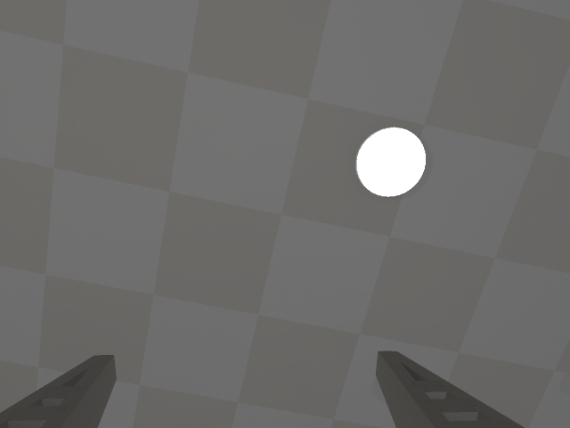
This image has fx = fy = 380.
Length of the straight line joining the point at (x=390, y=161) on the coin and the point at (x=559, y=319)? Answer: 3.7 inches
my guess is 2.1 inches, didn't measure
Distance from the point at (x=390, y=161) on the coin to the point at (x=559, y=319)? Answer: 3.7 inches
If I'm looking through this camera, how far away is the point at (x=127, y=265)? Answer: 5.4 inches
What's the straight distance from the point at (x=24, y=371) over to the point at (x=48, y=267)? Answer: 1.9 inches
